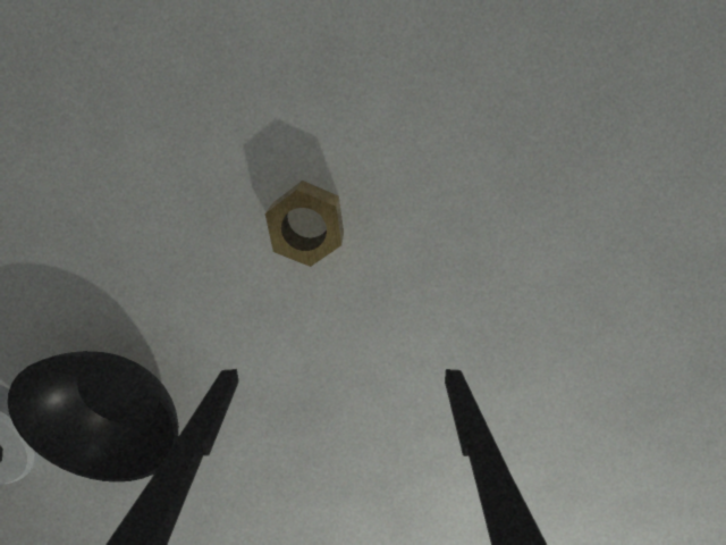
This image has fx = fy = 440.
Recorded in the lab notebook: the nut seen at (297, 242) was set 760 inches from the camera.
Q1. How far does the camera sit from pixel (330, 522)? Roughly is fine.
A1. 15 inches.

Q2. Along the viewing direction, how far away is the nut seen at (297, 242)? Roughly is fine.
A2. About 10 inches, going by the photo. Is 760 inches a typo?

